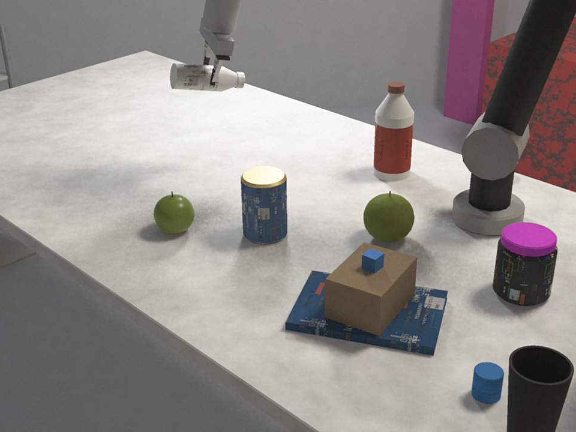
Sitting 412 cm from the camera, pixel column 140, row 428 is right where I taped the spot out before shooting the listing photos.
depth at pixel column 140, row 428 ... 412 cm
